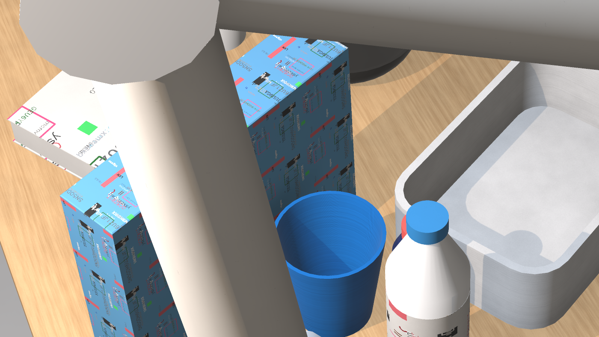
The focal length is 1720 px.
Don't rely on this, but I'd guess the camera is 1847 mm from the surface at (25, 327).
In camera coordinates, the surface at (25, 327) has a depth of 2443 mm.
